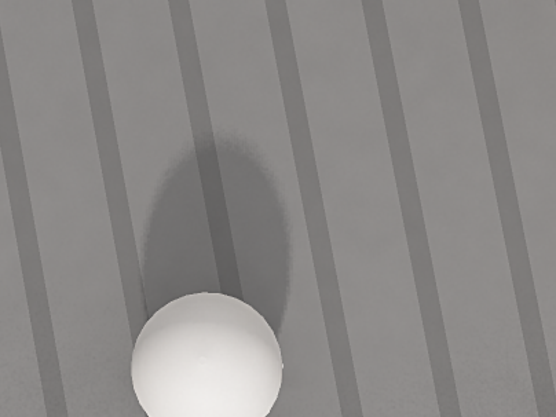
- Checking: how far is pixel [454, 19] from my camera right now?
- Estimated at 33.8 inches.
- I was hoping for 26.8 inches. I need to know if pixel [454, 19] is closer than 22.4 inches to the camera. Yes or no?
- No.
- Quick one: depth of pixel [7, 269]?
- 33.6 inches or so.
